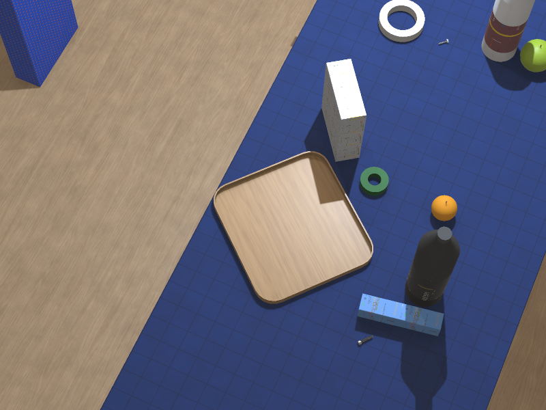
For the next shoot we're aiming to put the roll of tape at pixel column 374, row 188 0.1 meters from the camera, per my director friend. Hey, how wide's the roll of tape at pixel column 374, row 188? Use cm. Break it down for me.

Depth: about 265.2 cm
Opposite edges: (360, 181), (388, 181)
Apparent span = 388 - 360 = 28 px
Focal length: about 1120 px
True span = depth * apparent span / focal length = 265.2 * 28 / 1120 = 6.6 cm
